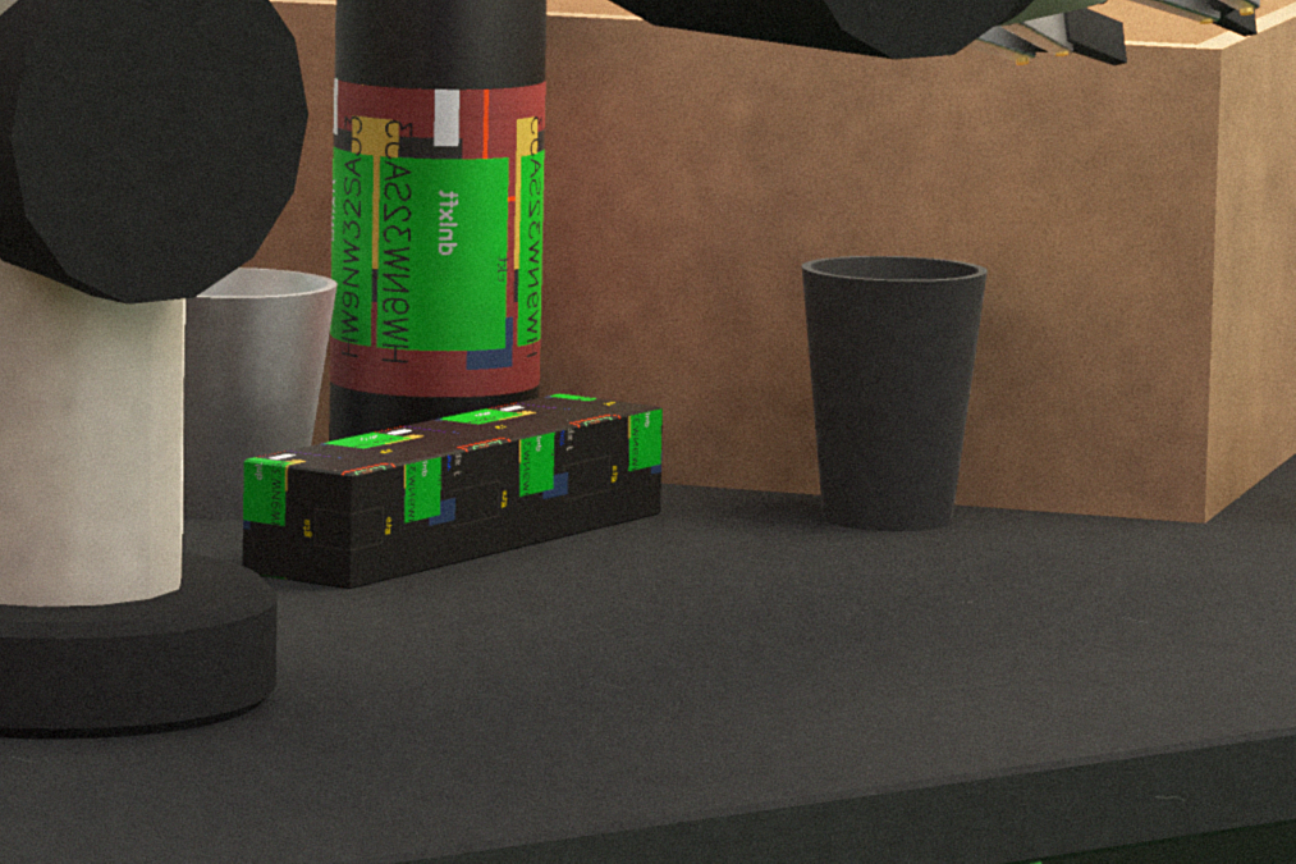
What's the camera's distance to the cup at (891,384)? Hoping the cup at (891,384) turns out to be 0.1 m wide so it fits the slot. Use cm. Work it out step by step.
Physical size ≈ 5.5 cm
Edges: (813, 393), (969, 393)
Size in the image = 969 − 813 = 156 px
Focal length ≈ 6420 px
Depth = focal length × physical size ÷ size in the image = 6420 × 5.5 ÷ 156 = 226.3 cm
